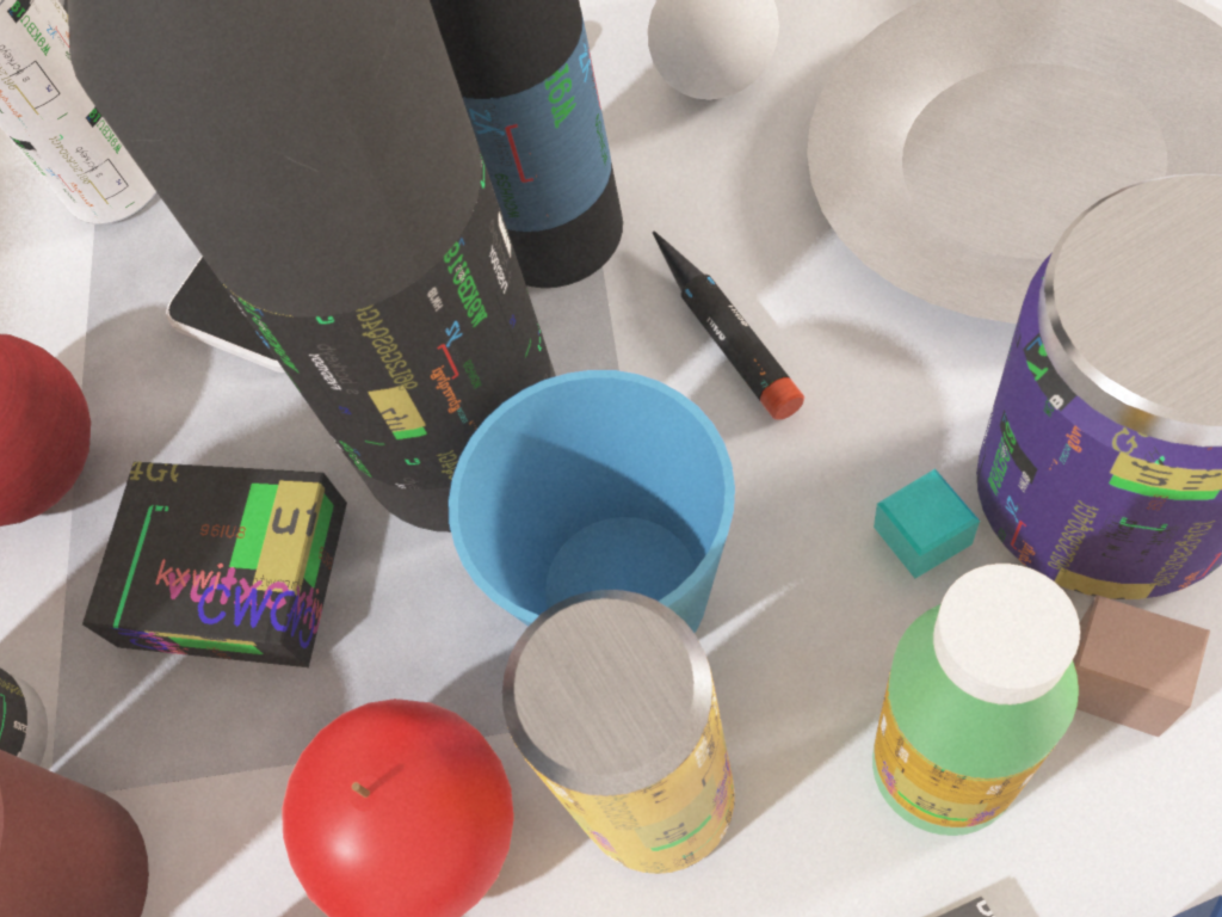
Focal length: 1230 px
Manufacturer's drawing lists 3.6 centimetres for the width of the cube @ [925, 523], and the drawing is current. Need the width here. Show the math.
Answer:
Actual span ≈ 3.6 cm (your figure)
There's nothing to calculate: the width is 3.6 cm.
